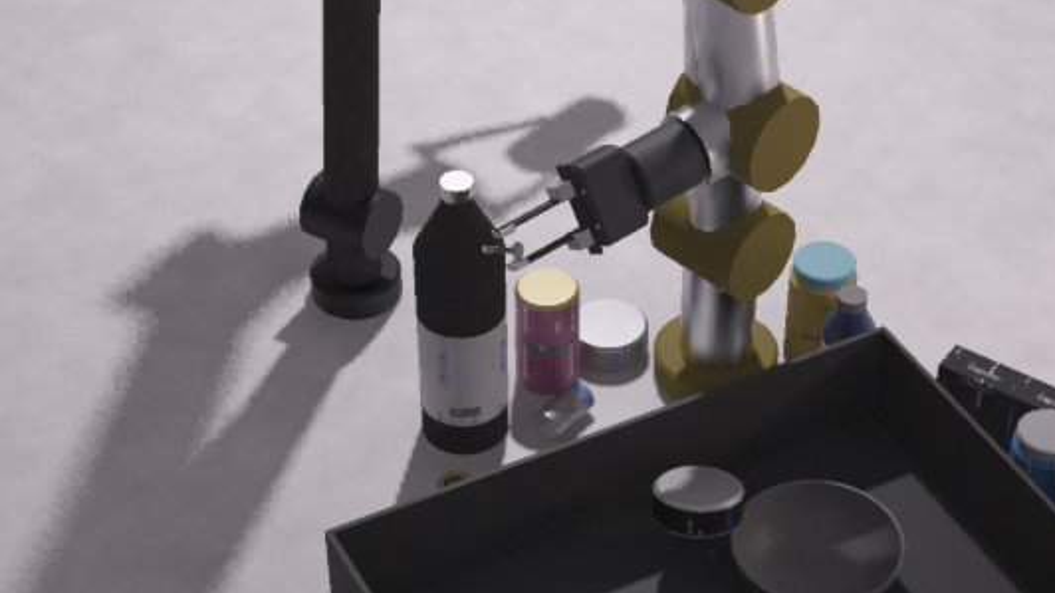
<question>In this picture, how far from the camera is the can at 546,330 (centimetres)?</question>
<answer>239 centimetres.</answer>
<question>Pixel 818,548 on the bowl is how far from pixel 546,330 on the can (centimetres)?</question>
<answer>35 centimetres.</answer>
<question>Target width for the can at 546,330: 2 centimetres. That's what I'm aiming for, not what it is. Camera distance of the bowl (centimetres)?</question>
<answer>229 centimetres.</answer>
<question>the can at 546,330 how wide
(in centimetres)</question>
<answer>6 centimetres.</answer>
